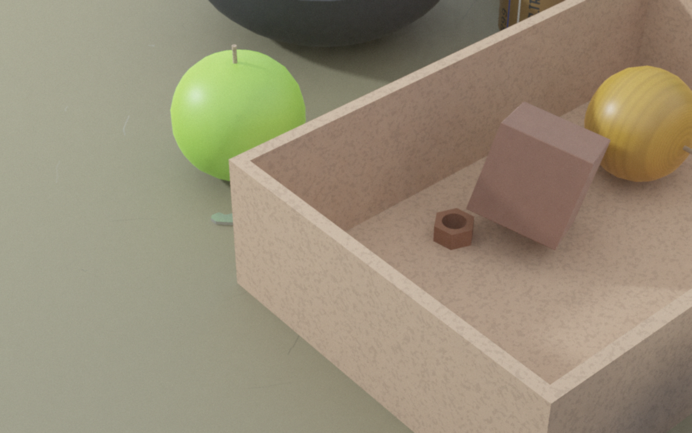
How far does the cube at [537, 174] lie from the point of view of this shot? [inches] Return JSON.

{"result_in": 25.1}

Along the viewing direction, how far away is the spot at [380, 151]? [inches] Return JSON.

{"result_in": 26.3}

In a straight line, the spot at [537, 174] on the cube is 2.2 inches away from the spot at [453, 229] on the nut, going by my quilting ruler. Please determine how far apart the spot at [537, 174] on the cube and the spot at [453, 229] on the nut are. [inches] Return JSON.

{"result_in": 2.2}

